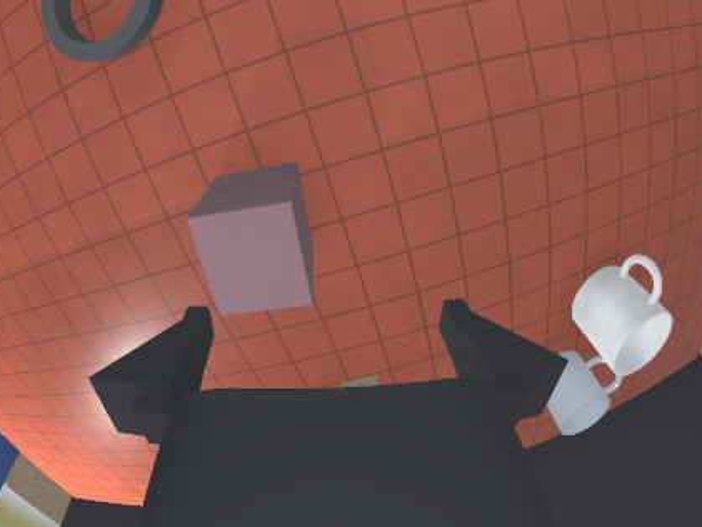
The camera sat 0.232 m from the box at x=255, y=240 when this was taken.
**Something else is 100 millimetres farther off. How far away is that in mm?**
332 millimetres

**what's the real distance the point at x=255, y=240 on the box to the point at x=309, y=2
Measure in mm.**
175 millimetres

